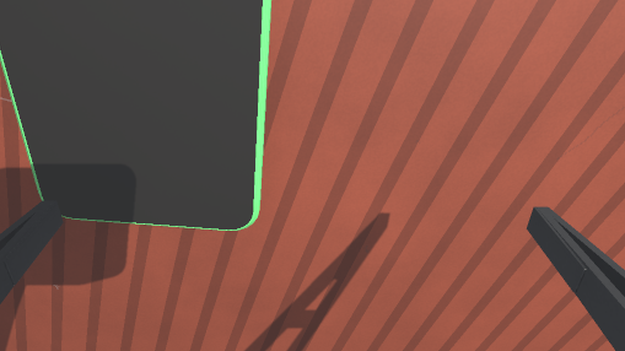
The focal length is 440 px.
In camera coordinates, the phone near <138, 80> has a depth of 4.9in.
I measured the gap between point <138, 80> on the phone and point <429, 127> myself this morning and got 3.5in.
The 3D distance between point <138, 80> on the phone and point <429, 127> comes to 3.5in.
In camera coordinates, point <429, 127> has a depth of 5.6in.
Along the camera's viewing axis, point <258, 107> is 5.1in out.
